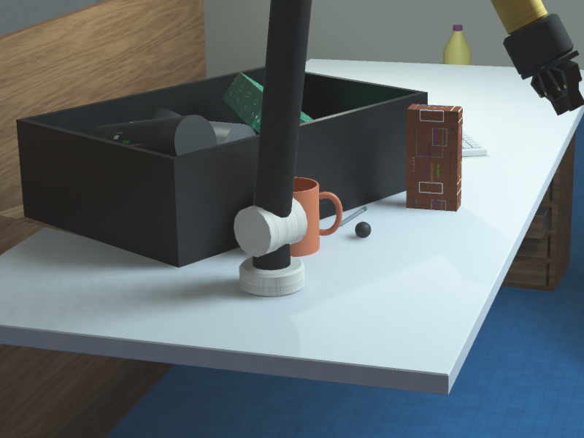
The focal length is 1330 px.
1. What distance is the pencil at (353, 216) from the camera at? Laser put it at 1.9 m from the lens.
1.9 m
